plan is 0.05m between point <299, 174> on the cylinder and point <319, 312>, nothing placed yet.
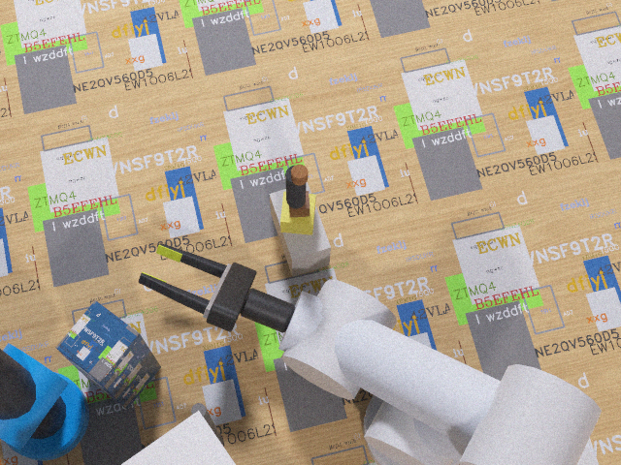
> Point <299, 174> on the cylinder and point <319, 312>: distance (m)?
Approximately 0.2m.
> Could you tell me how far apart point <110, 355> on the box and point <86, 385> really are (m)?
Approximately 0.21m.
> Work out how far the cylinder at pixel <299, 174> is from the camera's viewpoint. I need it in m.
1.22m from the camera.
